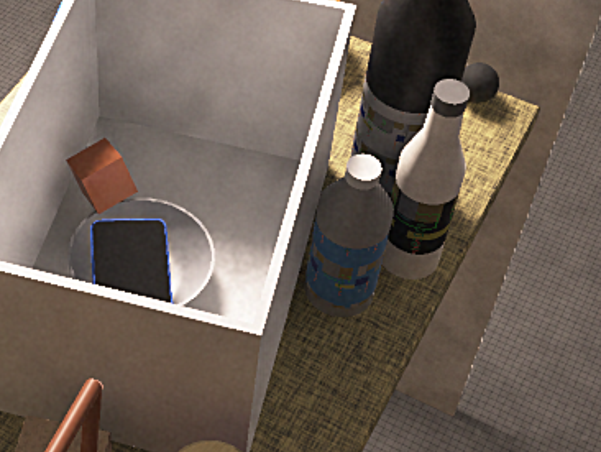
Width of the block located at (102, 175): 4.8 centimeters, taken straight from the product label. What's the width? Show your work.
Physical span = 4.8 cm (from the question)
Answer: 4.8 cm
